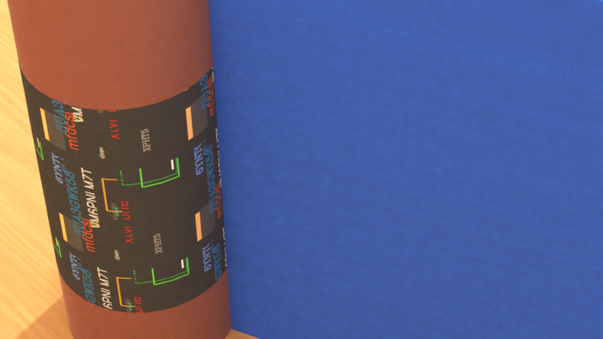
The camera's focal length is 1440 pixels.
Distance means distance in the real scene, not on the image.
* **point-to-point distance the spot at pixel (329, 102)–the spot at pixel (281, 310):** 12.6 cm
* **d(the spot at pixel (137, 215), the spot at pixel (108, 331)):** 7.3 cm
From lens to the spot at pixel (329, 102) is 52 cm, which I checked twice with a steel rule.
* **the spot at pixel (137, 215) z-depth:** 55.2 cm
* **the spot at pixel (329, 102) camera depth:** 52 cm
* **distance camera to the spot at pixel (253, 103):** 53.7 cm
